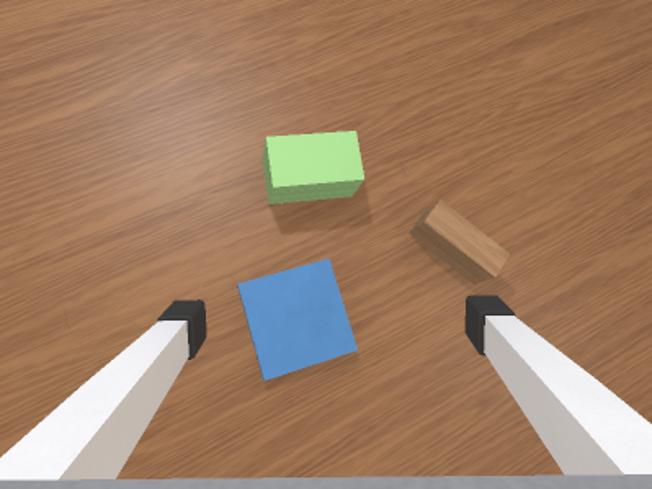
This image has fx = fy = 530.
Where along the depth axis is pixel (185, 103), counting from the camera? ~16.9 inches
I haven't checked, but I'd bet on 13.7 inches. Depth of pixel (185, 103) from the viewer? ~16.9 inches
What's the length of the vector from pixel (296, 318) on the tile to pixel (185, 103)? ~7.8 inches
